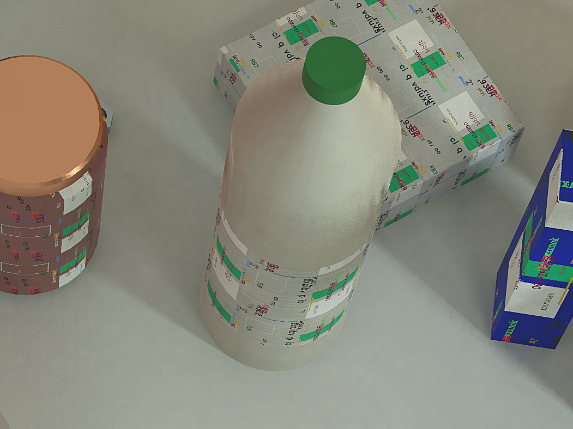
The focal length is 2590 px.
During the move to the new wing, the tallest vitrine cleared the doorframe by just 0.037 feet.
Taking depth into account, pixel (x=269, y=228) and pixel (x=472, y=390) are 0.8 feet apart.
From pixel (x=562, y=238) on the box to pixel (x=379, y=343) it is 0.6 feet.
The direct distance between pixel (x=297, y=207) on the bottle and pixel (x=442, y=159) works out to 0.8 feet.
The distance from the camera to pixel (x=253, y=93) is 4.4 feet.
